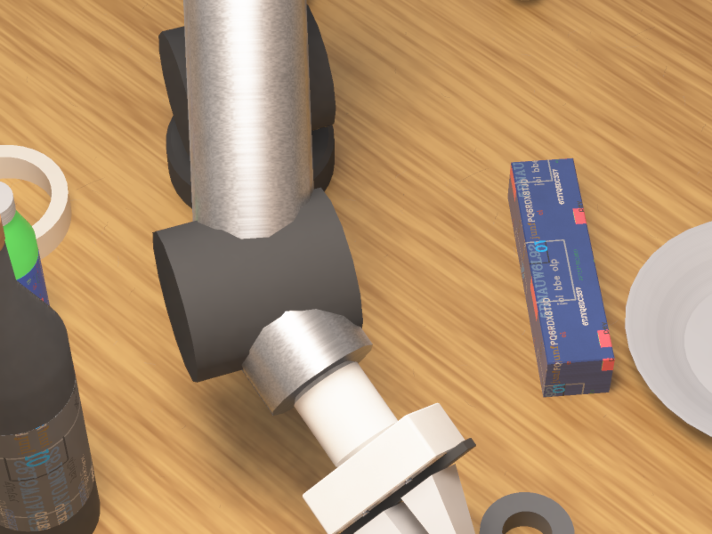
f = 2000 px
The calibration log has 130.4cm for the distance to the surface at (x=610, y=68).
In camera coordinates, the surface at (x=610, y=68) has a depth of 130.4cm.
